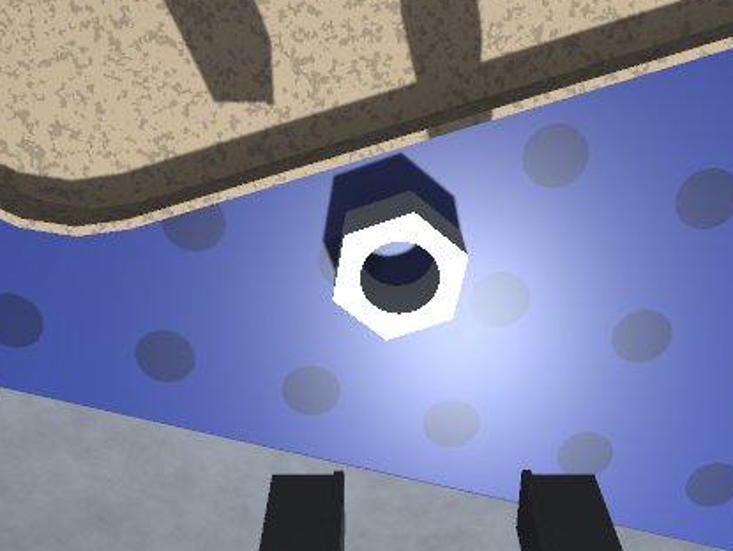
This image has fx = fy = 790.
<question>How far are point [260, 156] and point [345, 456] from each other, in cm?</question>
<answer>about 10.1 centimetres</answer>
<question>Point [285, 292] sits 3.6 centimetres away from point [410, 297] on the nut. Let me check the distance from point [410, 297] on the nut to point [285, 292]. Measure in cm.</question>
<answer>3.6 centimetres</answer>
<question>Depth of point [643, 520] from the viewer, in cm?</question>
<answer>about 25.8 centimetres</answer>
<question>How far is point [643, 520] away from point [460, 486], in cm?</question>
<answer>about 6.2 centimetres</answer>
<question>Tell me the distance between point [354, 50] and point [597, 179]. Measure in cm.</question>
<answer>about 7.3 centimetres</answer>
